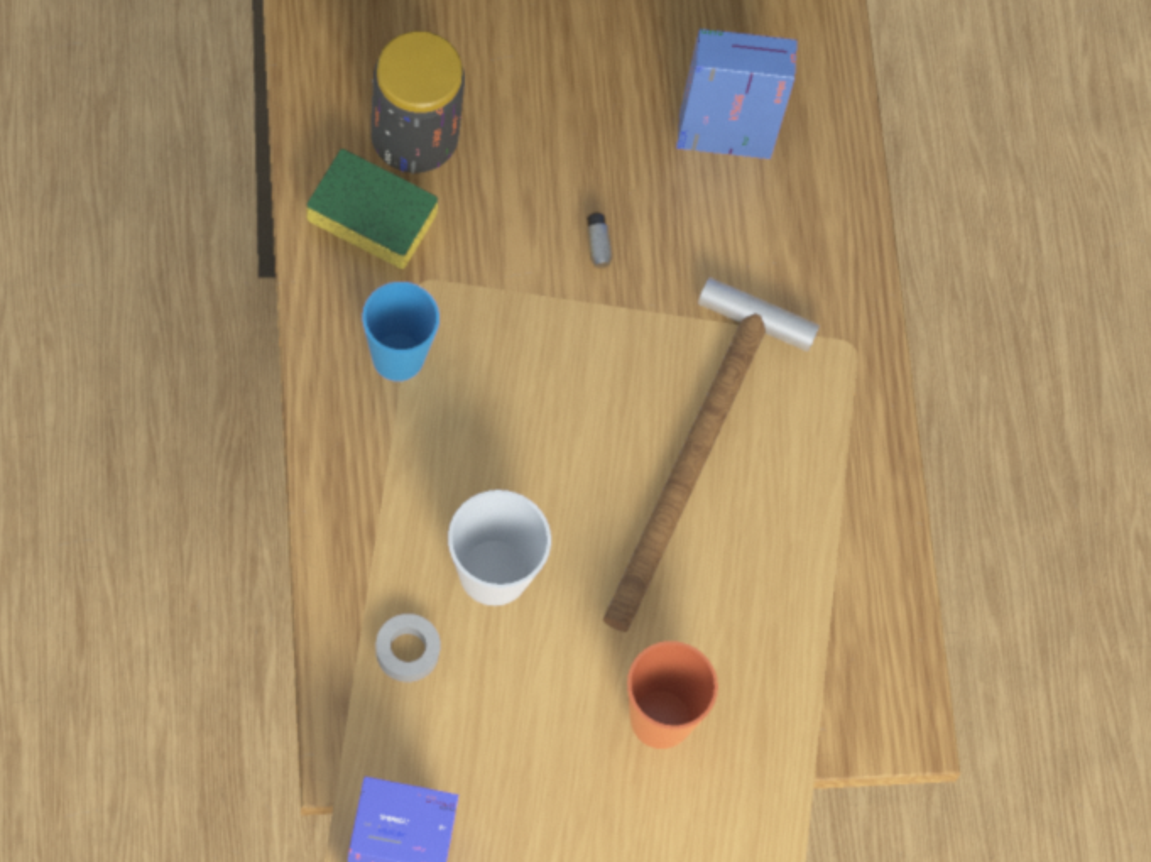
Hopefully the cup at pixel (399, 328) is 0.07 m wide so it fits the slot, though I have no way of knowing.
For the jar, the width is 0.08 m.
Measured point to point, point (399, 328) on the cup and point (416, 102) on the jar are 0.21 m apart.
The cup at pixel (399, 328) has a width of 0.06 m.
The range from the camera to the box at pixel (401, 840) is 2.9 m.
